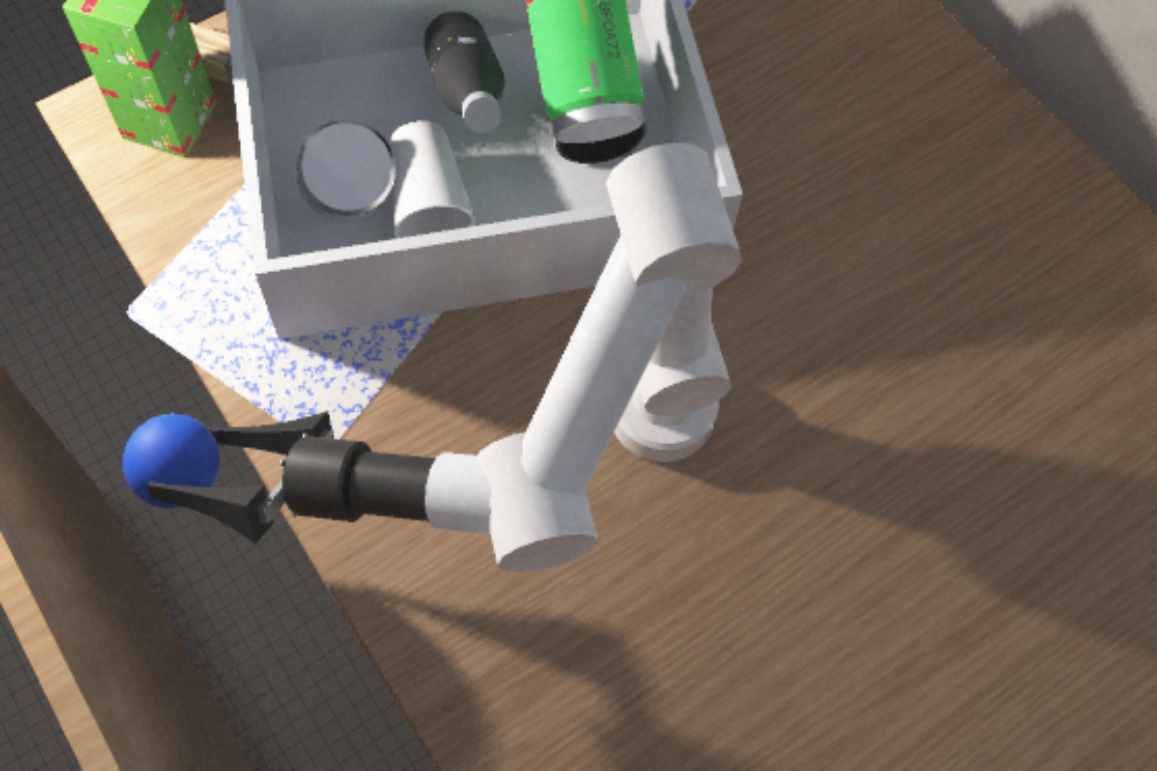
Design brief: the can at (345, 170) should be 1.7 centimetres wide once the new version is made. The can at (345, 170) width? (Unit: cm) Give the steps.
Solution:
Distance from the camera: about 119.0 cm
Opposite edges: (297, 170), (394, 170)
Apparent size = 394 - 297 = 97 px
Focal length: about 1380 px
True size = distance from the camera * apparent size / focal length = 119.0 * 97 / 1380 = 8.4 cm
